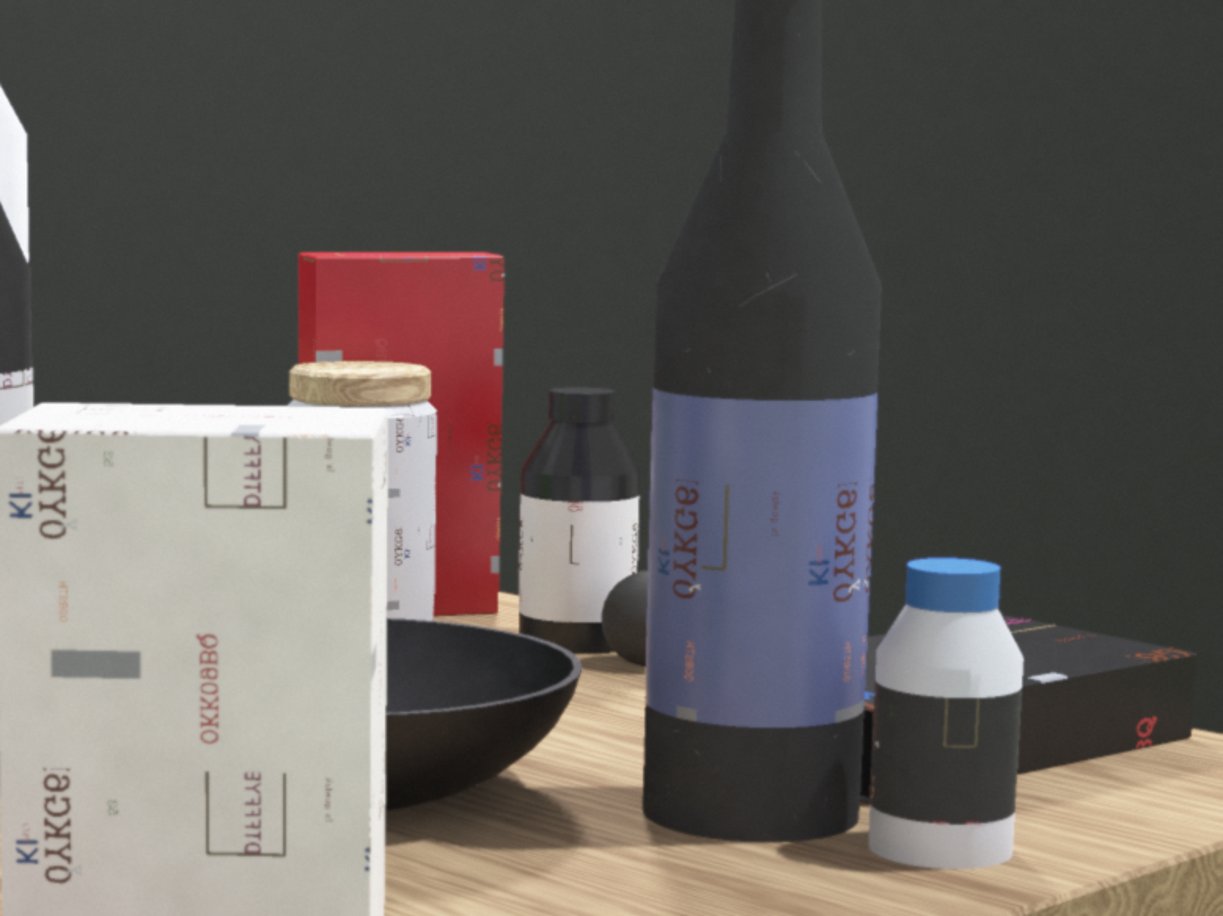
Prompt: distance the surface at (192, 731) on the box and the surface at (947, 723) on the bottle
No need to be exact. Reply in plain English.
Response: Going straight from the surface at (192, 731) on the box to the surface at (947, 723) on the bottle covers 30 cm.

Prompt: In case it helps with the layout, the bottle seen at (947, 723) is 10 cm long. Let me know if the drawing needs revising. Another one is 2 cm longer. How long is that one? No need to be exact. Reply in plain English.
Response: Going by the figure you gave, it's 12 cm.

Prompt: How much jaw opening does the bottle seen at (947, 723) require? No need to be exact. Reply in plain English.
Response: For the bottle seen at (947, 723), the width is 5 cm.

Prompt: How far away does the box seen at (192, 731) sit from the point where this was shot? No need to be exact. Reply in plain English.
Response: The box seen at (192, 731) has a depth from the camera of 64 cm.

